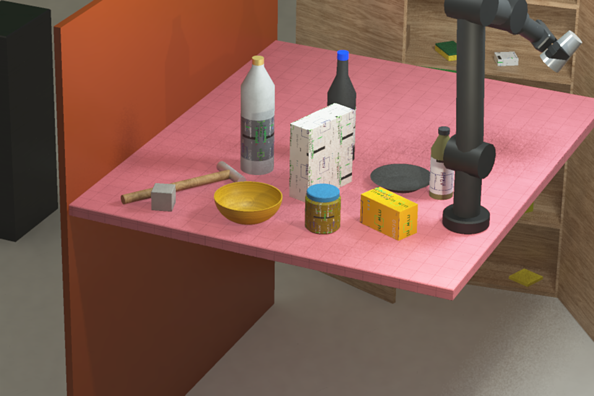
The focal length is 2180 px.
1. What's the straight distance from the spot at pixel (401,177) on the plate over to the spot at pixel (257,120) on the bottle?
approximately 0.4 m
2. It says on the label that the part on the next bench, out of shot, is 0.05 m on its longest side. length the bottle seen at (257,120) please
approximately 0.32 m
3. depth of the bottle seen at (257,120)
approximately 5.61 m
